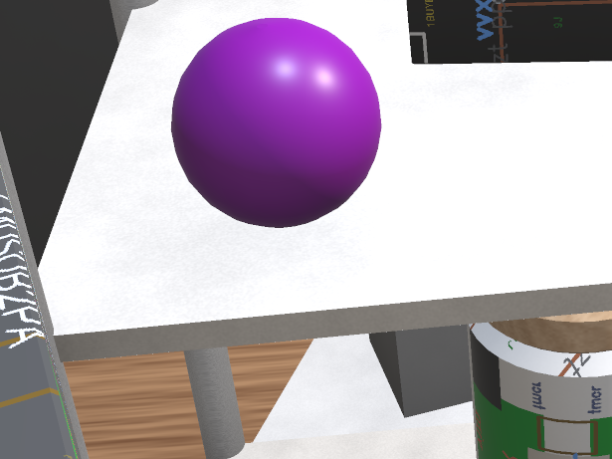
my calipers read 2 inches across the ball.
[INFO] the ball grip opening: 2 inches.
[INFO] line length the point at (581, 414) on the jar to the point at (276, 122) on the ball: 7 inches.
